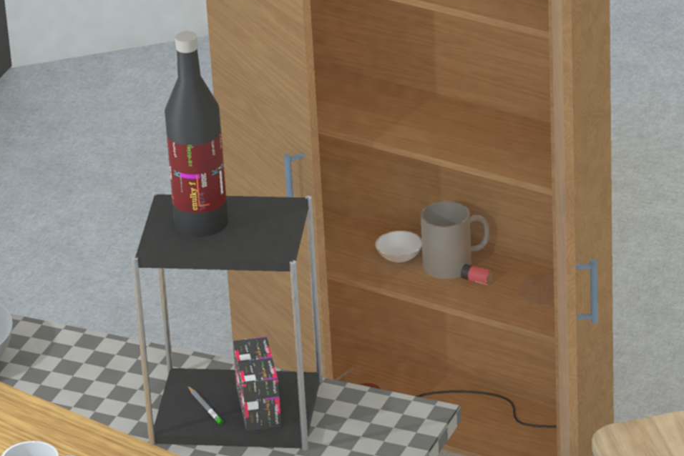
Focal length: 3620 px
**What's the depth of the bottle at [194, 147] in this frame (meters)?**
Approx. 4.99 meters.

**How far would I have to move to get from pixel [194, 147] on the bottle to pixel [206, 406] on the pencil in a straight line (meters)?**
Approx. 0.44 meters.

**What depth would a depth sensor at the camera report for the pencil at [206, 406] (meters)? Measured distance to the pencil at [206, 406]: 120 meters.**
About 5.23 meters, going by the photo. Is 120 meters a typo?

